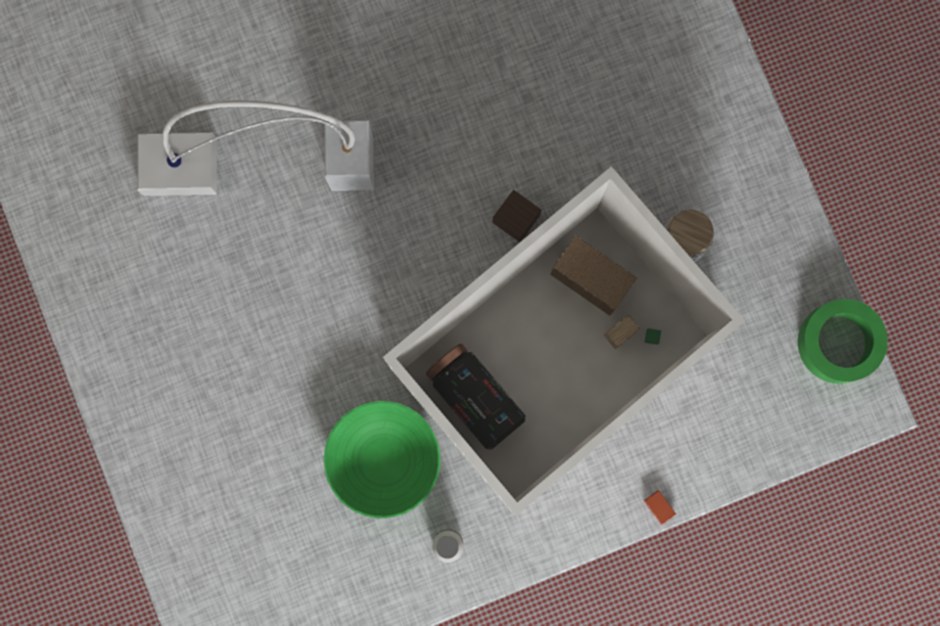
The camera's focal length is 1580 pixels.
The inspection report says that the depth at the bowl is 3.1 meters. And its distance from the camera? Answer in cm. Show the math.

Distance = 310.0 cm (as stated)
No estimate is needed, so the answer is 310.0 cm.
